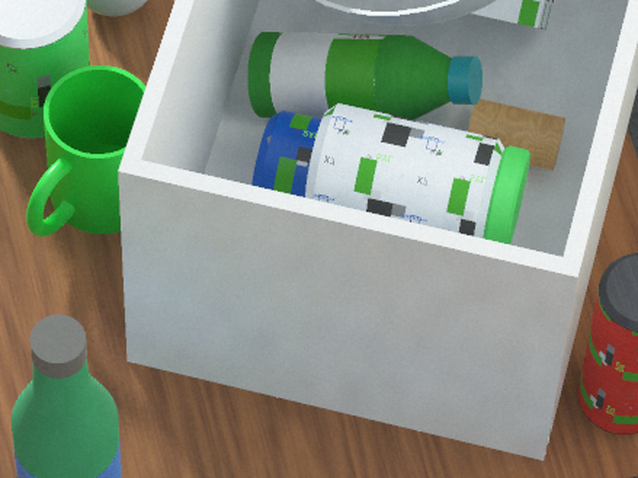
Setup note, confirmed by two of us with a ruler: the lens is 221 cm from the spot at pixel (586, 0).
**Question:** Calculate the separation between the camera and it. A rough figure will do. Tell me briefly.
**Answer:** Along the camera's viewing axis, the spot at pixel (586, 0) is 221 cm out.

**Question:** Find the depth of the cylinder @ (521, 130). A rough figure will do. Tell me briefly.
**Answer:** The distance from the camera to the cylinder @ (521, 130) is 212 cm.

